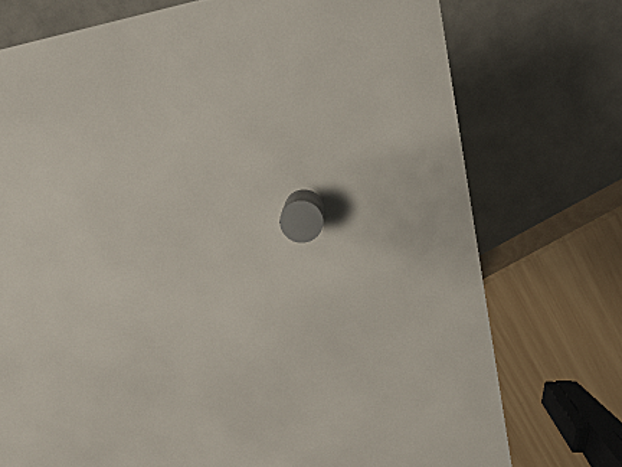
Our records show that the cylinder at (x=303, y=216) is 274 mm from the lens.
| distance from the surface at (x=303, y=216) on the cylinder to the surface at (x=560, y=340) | 185 mm. |
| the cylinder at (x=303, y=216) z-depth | 274 mm. |
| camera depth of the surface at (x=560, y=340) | 322 mm. |
